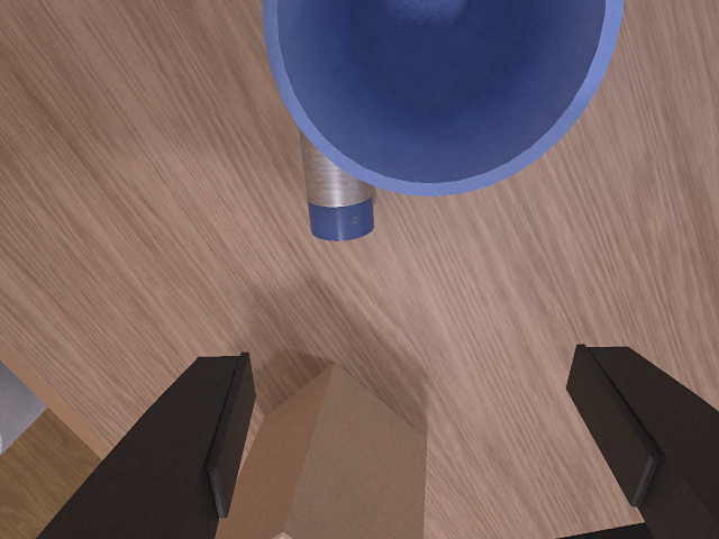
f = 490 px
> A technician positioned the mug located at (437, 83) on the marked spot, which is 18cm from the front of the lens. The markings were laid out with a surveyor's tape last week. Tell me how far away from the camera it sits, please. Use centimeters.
18
